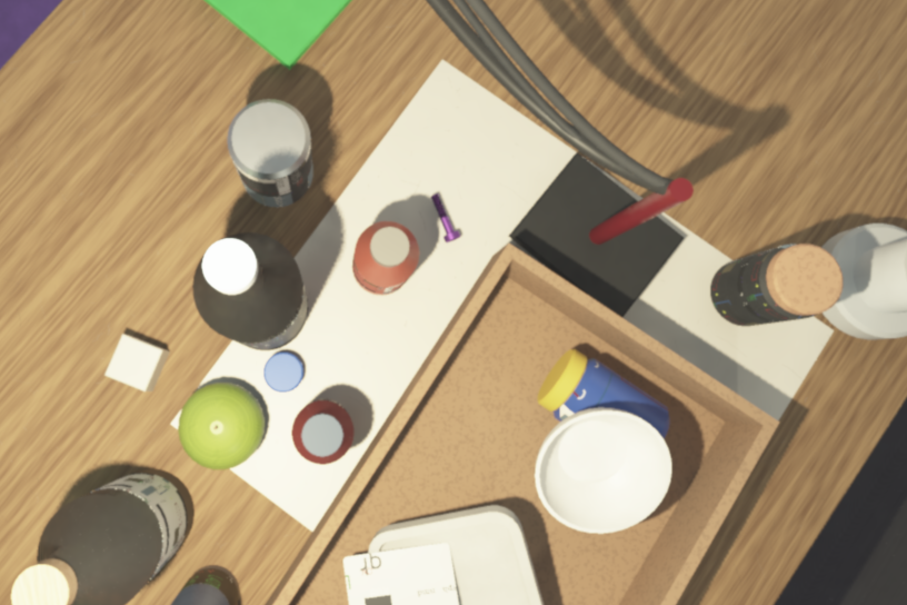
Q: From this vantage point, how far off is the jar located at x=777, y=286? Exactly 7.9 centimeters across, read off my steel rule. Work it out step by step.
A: Actual size: about 7.9 cm (your figure)
Edge pixels: (770, 249), (782, 321)
Size in the image = sqrt((782 - 770)^2 + (321 - 249)^2) = 73 px
Focal length: about 910 px
Depth = focal length * actual size / size in the image = 910 * 7.9 / 73 = 98.5 cm
